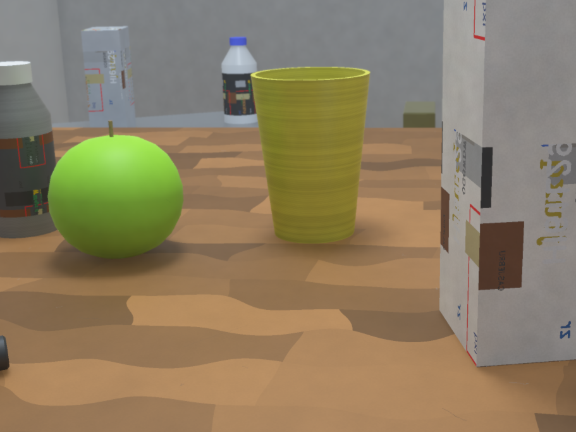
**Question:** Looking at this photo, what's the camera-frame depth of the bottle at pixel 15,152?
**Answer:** Relative to the camera, the bottle at pixel 15,152 sits at a depth of 23.2 in.

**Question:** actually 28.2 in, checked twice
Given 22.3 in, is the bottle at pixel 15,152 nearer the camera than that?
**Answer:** No.

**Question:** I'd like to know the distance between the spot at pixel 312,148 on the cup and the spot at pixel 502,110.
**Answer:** From the spot at pixel 312,148 on the cup to the spot at pixel 502,110 it is 9.9 in.

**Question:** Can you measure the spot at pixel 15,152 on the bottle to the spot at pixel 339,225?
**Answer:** Measured point to point, the spot at pixel 15,152 on the bottle and the spot at pixel 339,225 are 10.8 in apart.

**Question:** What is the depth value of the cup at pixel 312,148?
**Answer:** The depth at the cup at pixel 312,148 is 26.1 in.

